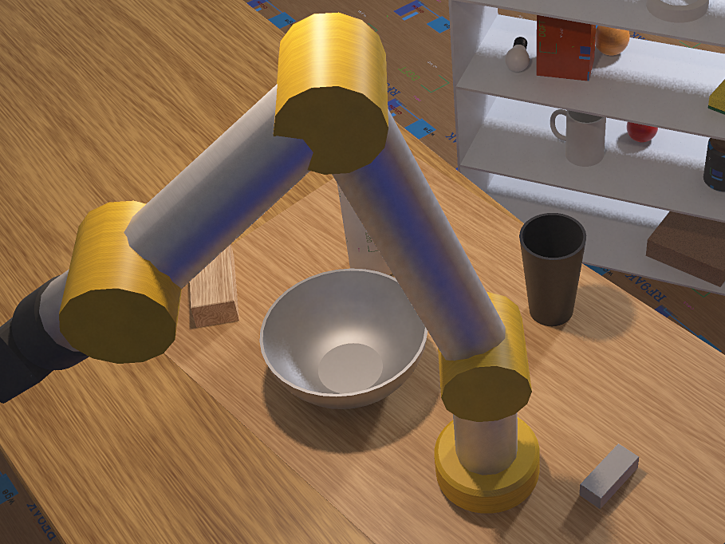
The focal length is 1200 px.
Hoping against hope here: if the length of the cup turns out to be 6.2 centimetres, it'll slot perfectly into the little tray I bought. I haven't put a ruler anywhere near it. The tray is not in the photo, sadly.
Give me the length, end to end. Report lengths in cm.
11.7
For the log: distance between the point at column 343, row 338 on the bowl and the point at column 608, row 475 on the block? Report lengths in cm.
31.3
